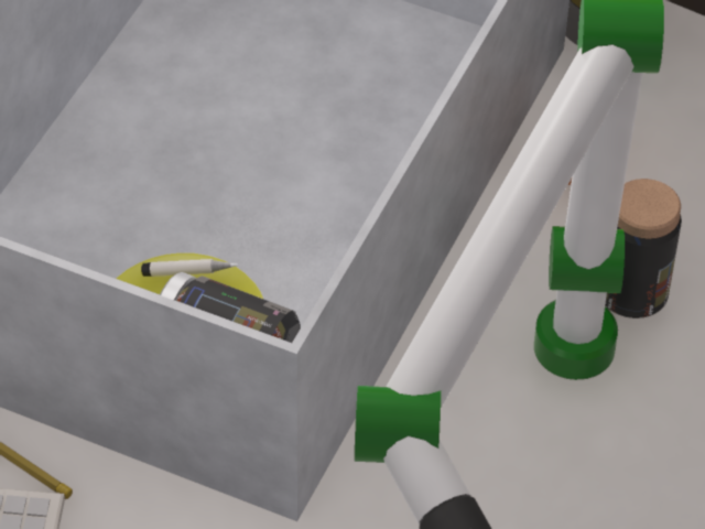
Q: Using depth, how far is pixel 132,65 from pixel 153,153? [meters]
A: 0.1
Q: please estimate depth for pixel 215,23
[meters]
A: 2.4
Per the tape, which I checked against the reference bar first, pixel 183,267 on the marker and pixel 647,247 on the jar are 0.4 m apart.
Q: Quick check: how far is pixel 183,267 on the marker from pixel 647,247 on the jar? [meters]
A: 0.4
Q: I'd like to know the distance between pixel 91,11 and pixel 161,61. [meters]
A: 0.1
